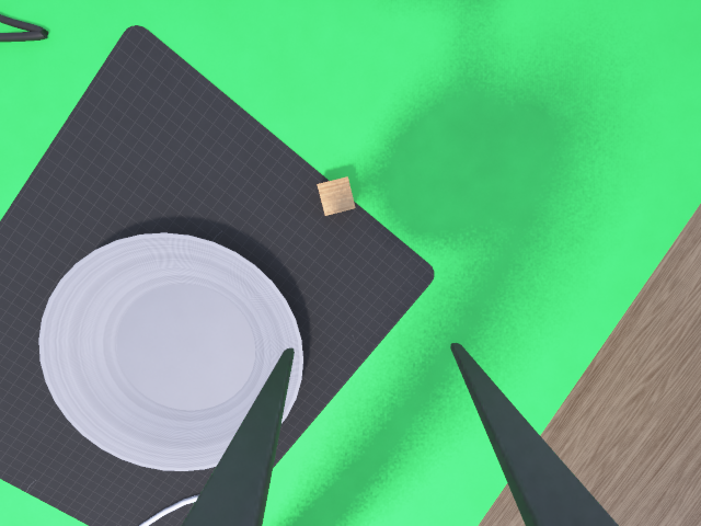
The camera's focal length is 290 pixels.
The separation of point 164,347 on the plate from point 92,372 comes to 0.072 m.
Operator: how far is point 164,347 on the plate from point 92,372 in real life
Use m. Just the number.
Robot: 0.072
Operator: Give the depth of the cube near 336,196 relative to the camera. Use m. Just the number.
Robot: 0.265
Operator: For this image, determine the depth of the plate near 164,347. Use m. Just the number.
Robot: 0.304
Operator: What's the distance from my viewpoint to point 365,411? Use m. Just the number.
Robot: 0.336
